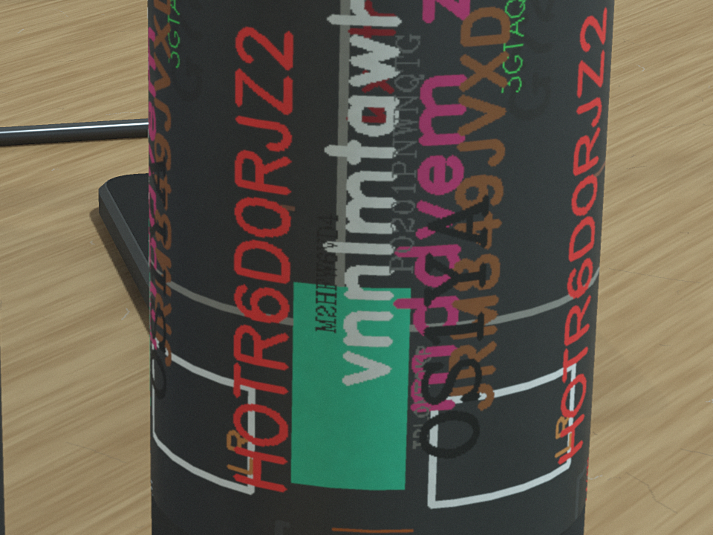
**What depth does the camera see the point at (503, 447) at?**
30.5cm.

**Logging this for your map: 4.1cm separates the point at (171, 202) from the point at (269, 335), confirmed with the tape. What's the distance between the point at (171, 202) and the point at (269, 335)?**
4.1cm.

